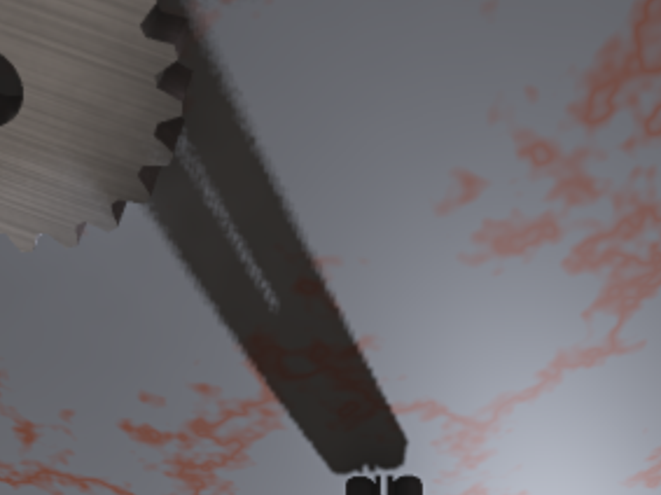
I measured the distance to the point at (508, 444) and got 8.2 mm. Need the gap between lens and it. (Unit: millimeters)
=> Roughly 117 mm. The 8.2 mm figure must have the wrong number or unit.
